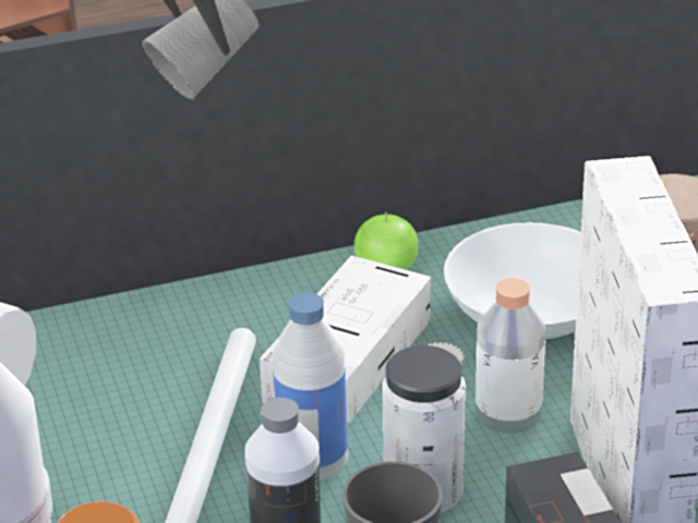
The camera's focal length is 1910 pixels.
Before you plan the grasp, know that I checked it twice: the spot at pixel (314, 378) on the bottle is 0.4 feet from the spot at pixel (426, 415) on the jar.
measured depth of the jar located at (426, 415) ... 5.8 feet
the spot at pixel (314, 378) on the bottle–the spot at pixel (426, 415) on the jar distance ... 0.4 feet
